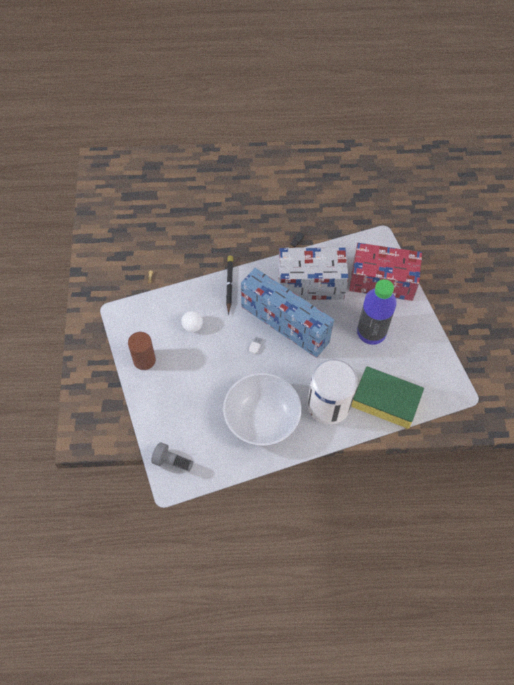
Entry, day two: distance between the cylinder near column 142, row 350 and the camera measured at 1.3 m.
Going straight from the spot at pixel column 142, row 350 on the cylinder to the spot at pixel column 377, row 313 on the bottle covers 0.4 m.
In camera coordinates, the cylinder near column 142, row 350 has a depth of 1.3 m.
